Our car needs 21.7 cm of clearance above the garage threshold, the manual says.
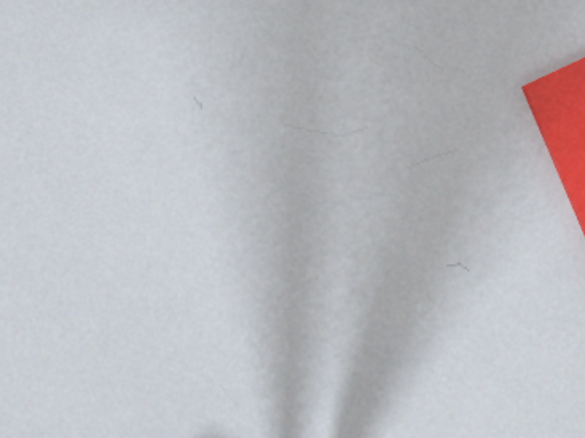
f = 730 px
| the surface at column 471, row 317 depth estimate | 15.4 cm. |
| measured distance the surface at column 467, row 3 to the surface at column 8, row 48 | 9.5 cm. |
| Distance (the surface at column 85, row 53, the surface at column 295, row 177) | 5.1 cm. |
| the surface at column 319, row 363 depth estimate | 15.5 cm. |
